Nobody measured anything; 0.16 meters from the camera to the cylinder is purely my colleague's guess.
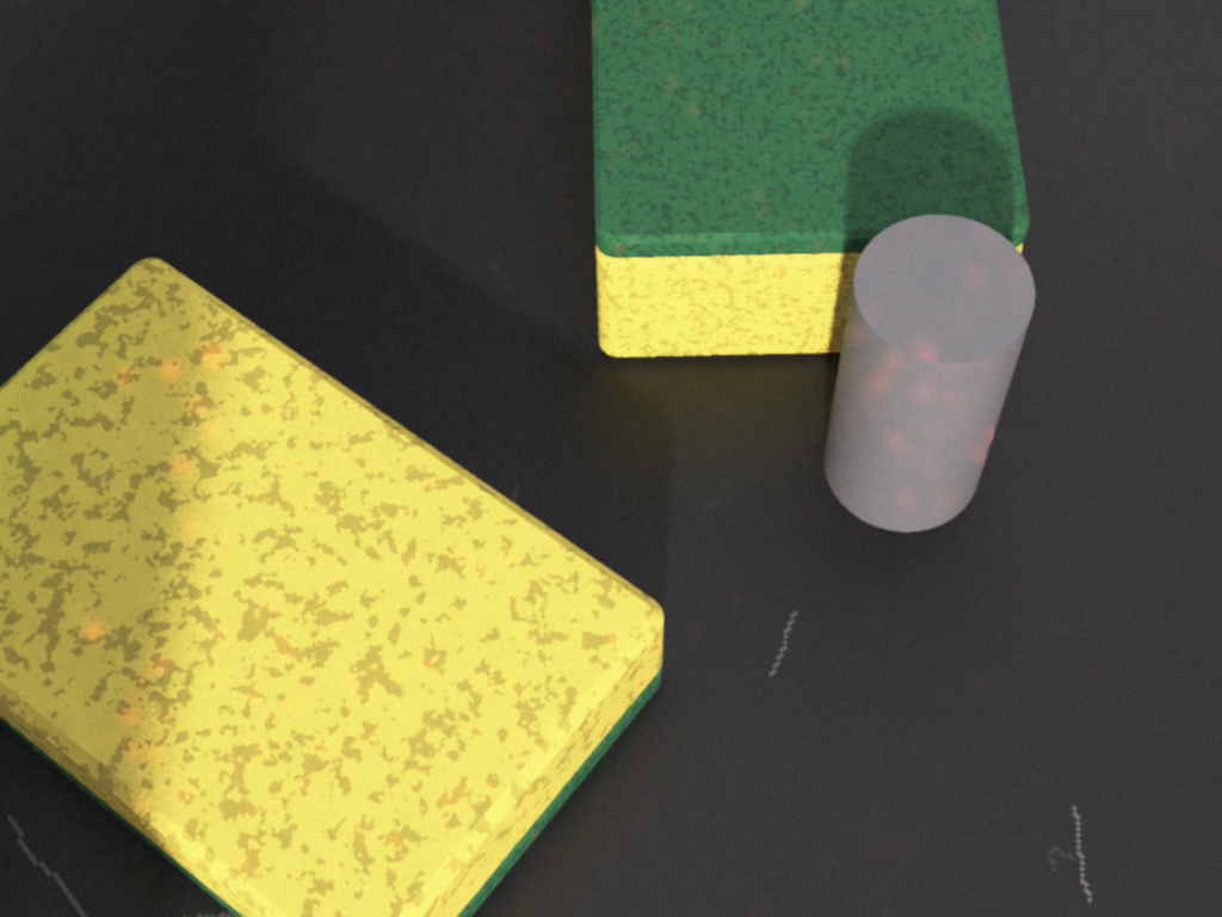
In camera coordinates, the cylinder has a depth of 0.284 meters.
